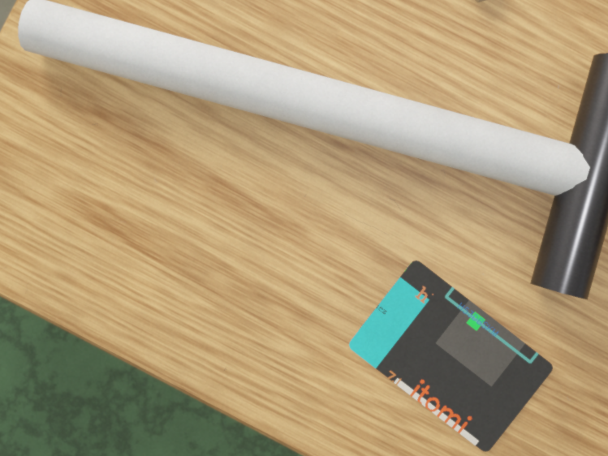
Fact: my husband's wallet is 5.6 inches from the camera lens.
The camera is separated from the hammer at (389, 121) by 12.9 inches.
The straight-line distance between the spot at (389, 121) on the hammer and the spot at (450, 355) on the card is 4.6 inches.
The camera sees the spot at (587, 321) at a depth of 13.8 inches.
